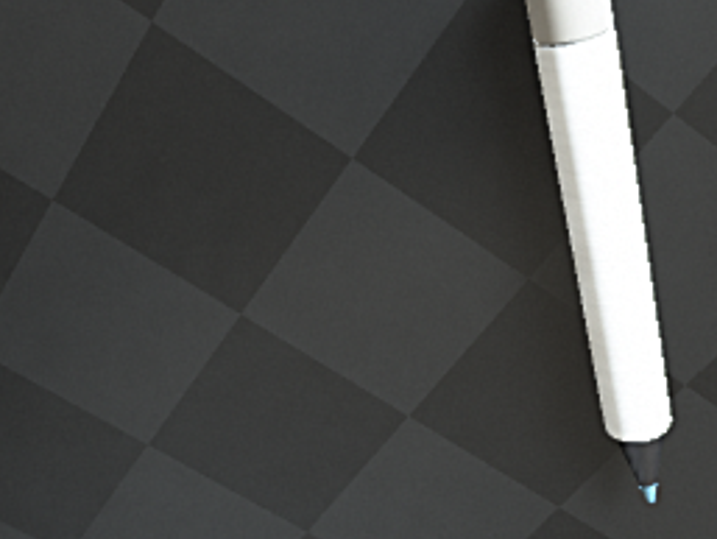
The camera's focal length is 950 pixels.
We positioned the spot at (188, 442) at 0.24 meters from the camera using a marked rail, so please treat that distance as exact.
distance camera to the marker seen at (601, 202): 0.183 meters
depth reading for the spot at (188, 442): 0.24 meters
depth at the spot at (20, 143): 0.209 meters
